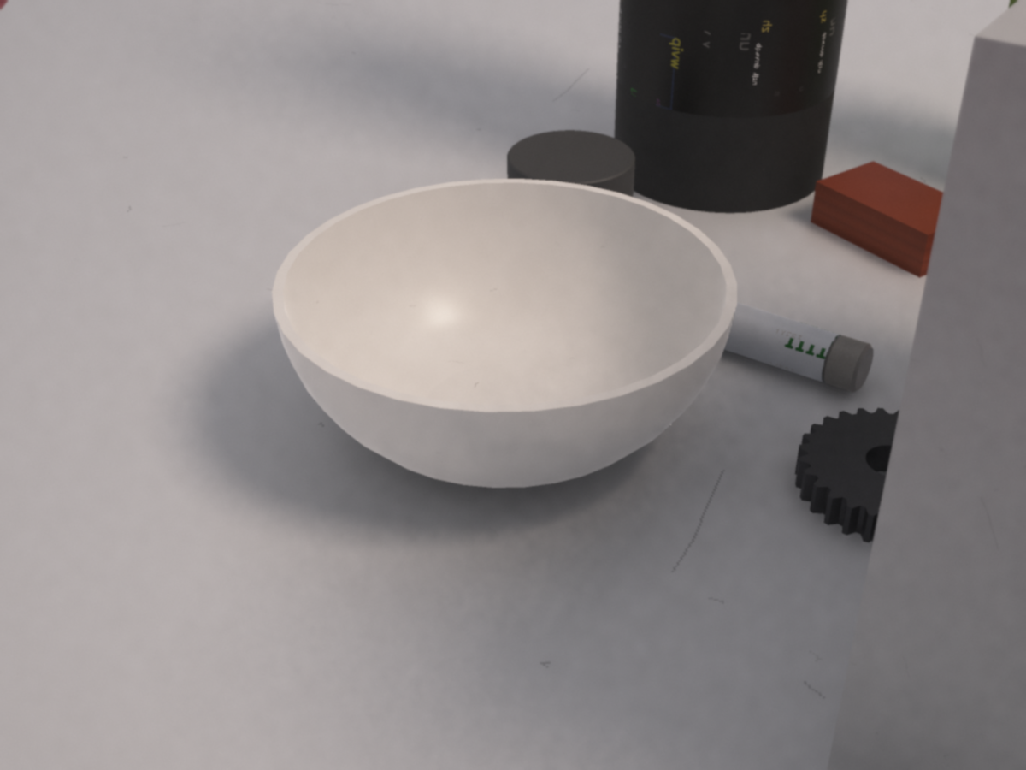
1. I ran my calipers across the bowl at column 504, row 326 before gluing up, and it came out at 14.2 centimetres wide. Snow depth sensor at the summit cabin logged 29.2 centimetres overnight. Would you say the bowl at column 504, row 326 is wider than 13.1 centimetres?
Yep
